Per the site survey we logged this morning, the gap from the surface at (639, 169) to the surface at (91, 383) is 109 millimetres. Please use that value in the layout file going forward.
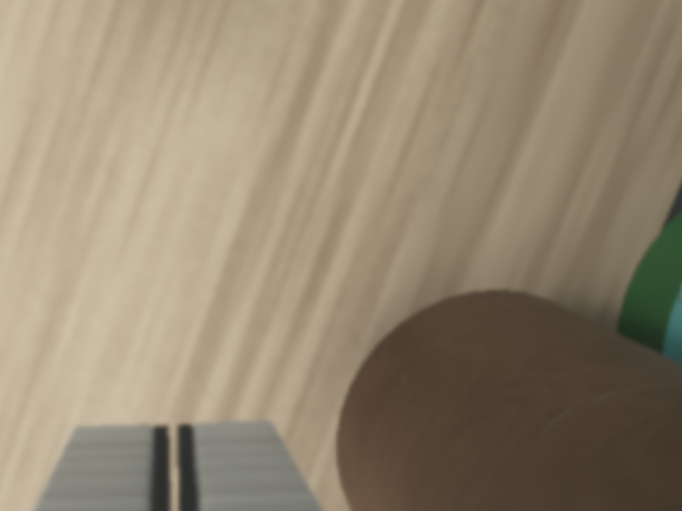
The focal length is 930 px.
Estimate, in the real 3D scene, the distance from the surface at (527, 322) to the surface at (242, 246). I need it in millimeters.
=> ~50 millimetres.
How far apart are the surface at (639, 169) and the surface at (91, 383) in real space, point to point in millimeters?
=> 109 millimetres.
